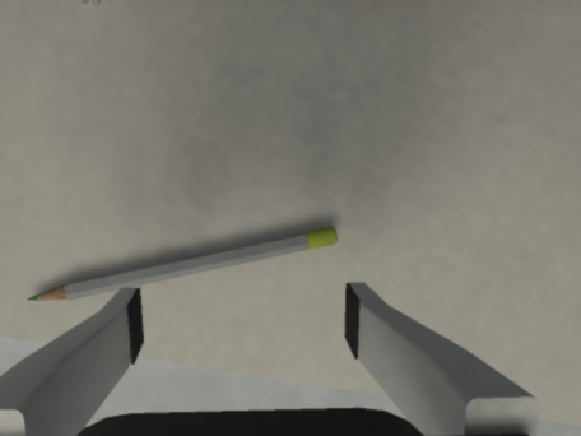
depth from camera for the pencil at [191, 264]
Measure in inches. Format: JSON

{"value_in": 8}

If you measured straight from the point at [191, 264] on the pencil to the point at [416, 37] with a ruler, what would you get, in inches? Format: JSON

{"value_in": 6.3}

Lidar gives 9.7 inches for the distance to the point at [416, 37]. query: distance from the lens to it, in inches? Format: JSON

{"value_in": 9.7}

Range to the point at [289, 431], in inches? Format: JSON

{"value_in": 2.9}

